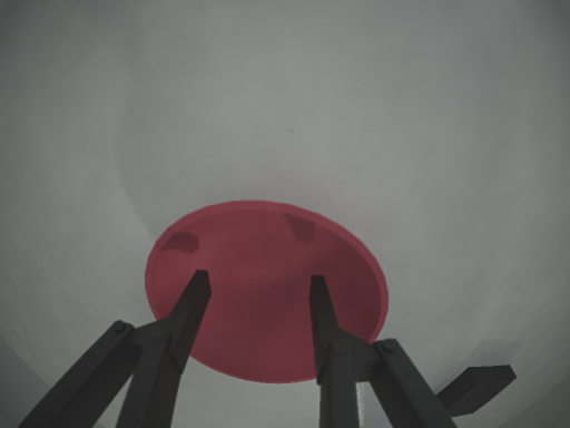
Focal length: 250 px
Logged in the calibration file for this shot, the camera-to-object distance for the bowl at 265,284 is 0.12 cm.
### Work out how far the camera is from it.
Roughly 0.116 metres. The 0.12 cm figure must have the wrong number or unit.

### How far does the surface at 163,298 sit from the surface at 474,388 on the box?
0.251 metres

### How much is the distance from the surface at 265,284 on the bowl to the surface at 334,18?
0.119 metres

